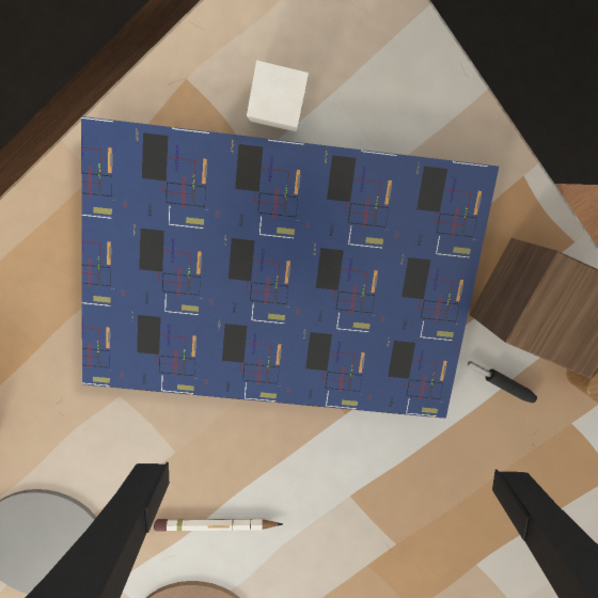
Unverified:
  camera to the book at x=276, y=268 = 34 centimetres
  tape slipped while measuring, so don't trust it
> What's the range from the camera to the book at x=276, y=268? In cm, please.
29.1
